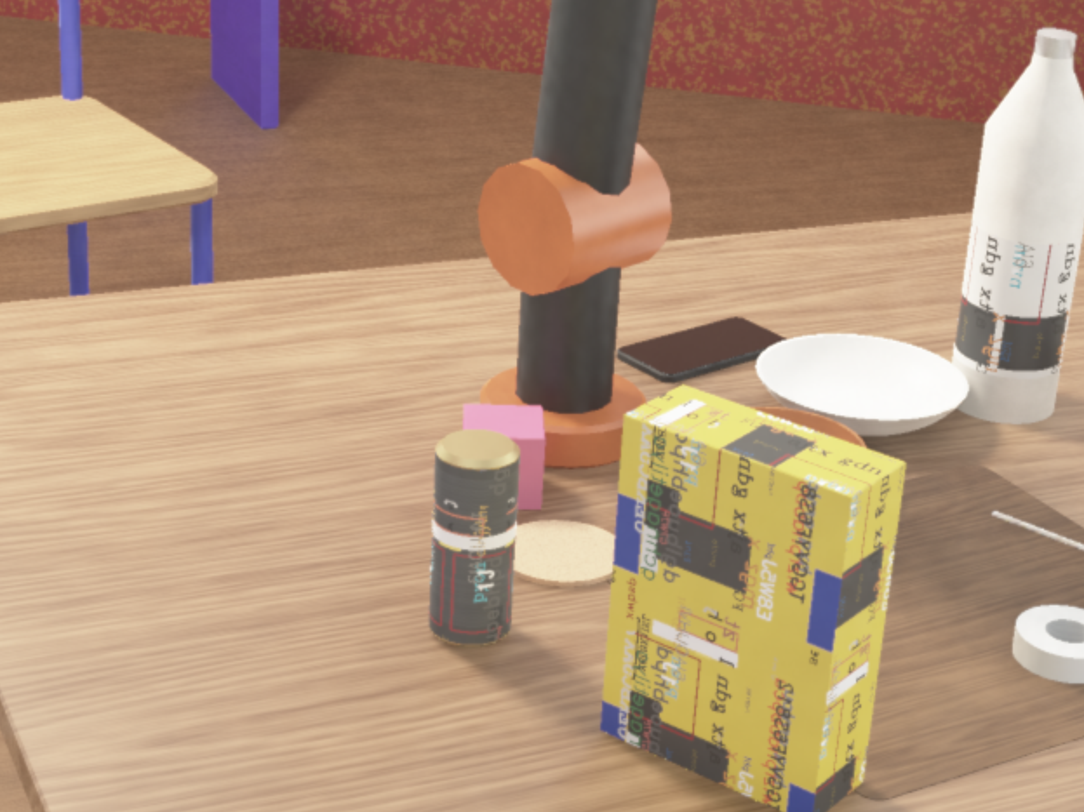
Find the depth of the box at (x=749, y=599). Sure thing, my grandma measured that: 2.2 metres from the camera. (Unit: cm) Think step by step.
Depth: about 220.0 cm (given)
Answer: 220.0 cm
